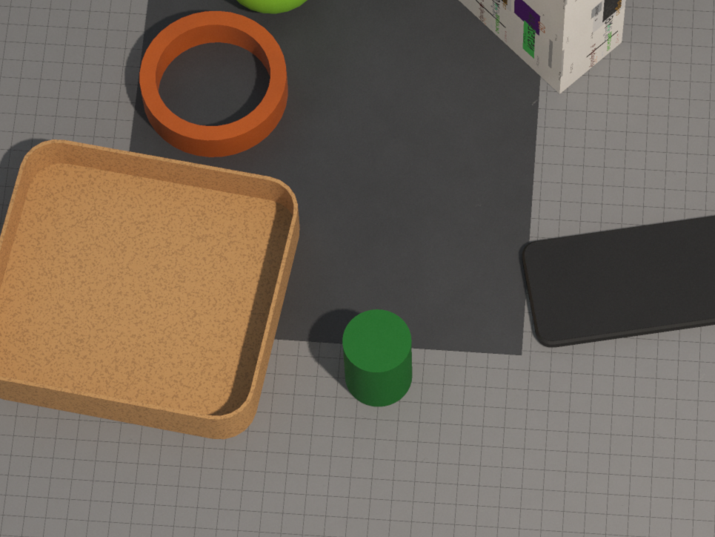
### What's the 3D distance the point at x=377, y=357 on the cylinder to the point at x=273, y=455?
0.1 m.

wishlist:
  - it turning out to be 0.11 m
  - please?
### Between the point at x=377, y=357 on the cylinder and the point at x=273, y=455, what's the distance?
0.1 m.

